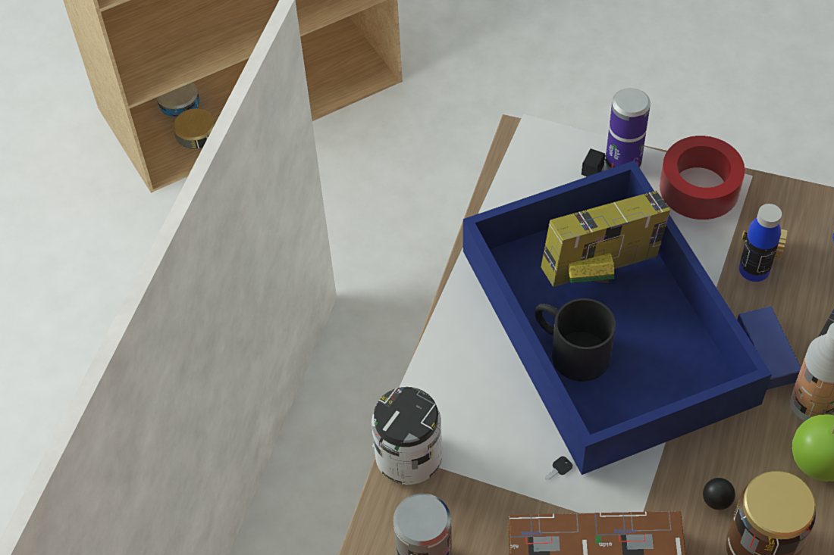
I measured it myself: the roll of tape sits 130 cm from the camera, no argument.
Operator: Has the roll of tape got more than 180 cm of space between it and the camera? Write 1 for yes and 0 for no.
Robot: 0
